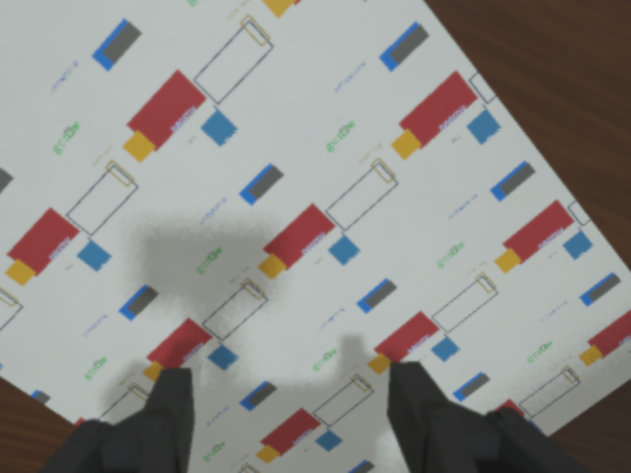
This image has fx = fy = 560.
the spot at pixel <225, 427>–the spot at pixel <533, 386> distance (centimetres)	14
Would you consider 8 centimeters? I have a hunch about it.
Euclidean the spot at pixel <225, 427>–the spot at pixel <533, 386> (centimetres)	14
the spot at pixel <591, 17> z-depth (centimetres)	20
